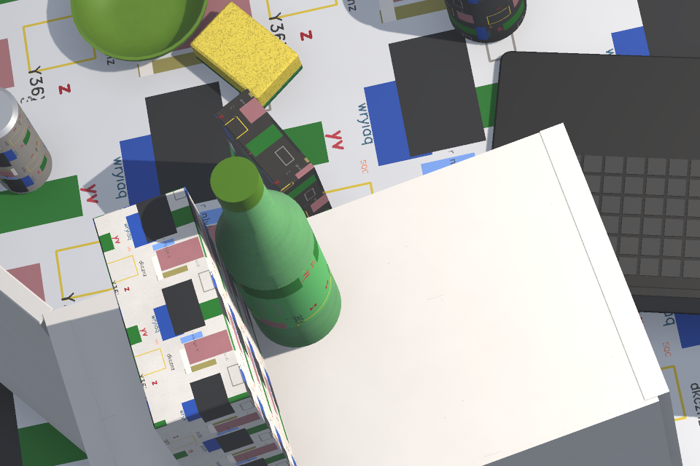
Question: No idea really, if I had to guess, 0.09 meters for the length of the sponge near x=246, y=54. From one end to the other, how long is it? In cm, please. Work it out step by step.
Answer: Depth: about 286.4 cm
Edge pixels: (208, 24), (285, 86)
Size in pixels = sqrt((285 - 208)^2 + (86 - 24)^2) = 99 px
Focal length: about 3130 px
Real size = depth * size in pixels / focal length = 286.4 * 99 / 3130 = 9.1 cm
